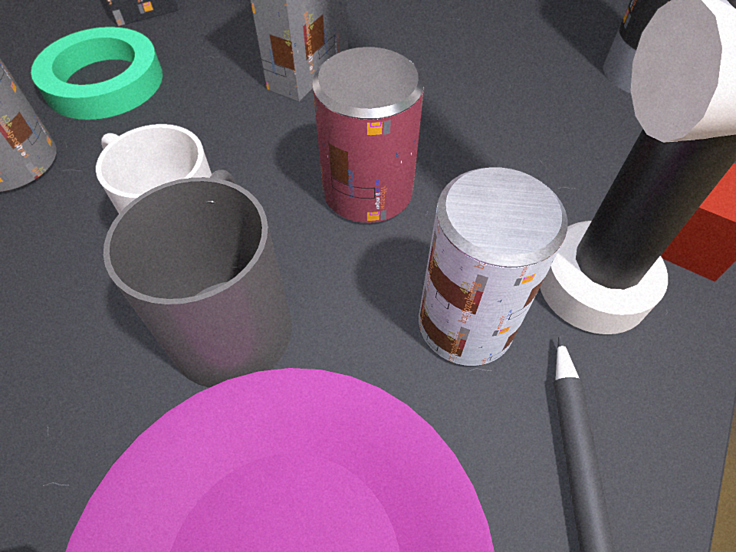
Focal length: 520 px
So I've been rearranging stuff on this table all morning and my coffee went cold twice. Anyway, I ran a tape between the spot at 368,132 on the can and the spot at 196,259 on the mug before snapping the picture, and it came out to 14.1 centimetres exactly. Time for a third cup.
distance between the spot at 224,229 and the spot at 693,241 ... 32.5 centimetres.
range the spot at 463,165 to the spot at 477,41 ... 18.9 centimetres.
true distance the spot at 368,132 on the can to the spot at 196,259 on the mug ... 14.1 centimetres.
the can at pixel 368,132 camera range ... 33.3 centimetres.
